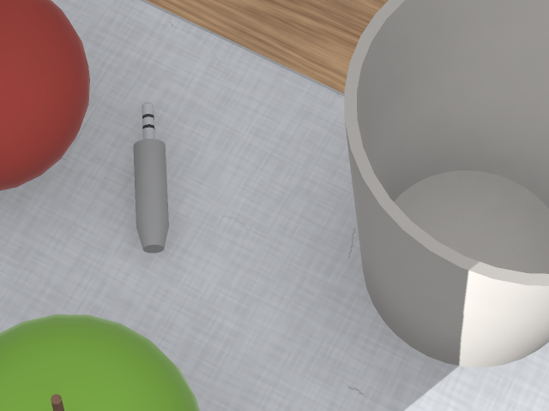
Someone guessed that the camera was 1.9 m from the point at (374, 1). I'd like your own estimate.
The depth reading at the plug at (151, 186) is 0.47 m.
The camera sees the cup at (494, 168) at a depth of 0.48 m.
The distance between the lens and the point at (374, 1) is 1.25 m.
